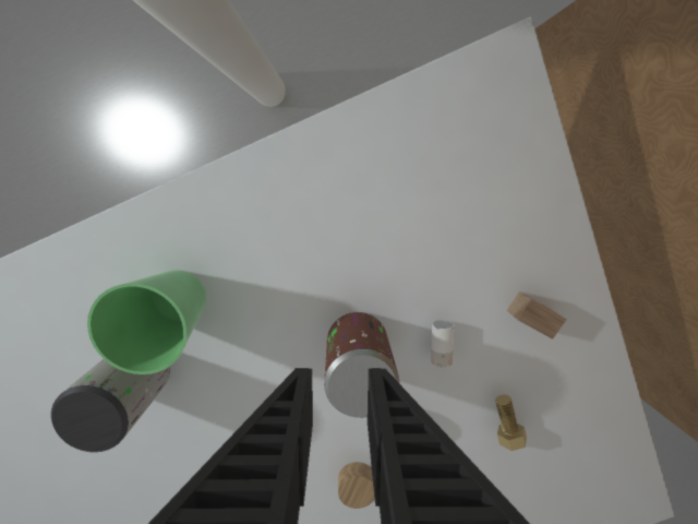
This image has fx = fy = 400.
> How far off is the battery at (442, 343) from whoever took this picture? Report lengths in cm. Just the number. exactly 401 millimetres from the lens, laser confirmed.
40.1
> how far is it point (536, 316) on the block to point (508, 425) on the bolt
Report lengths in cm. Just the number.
12.6
